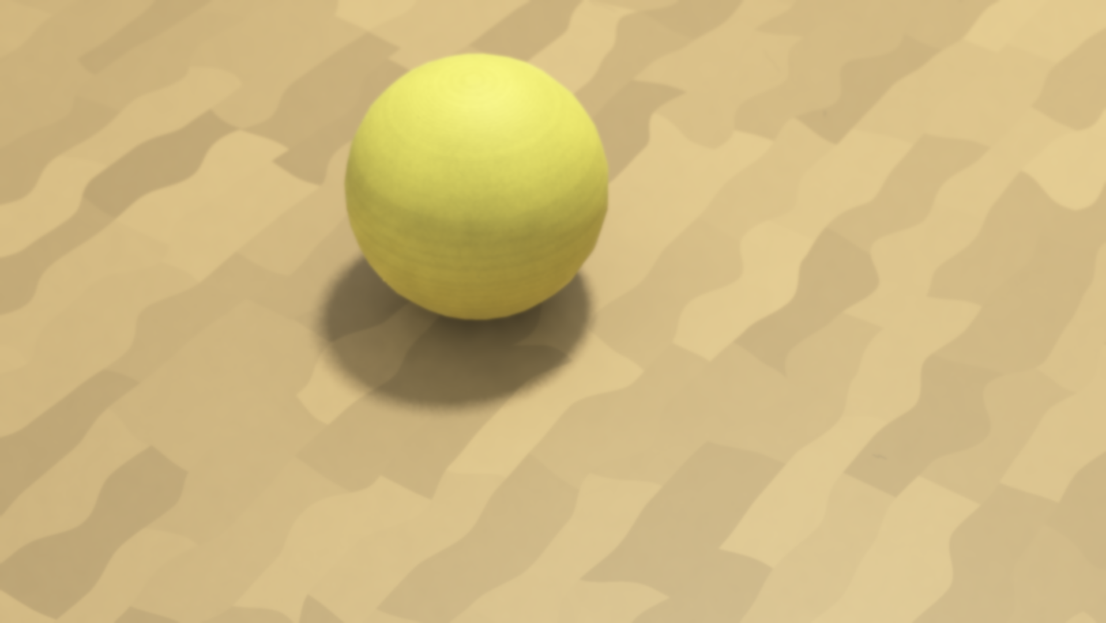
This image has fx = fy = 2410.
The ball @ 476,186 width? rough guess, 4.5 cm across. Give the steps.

Distance from the camera ≈ 50.7 cm
Endpoints: (344, 186), (607, 186)
Span in the image = 607 - 344 = 263 px
Actual span = distance from the camera · span in the image / focal length = 50.7 · 263 / 2410 = 5.5 cm
